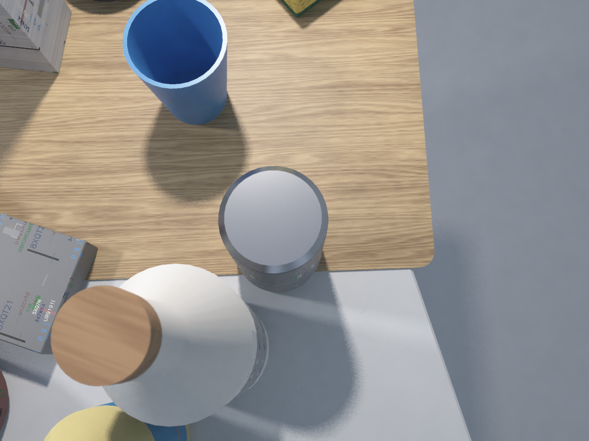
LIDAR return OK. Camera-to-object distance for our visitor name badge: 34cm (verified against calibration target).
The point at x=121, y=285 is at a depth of 31cm.
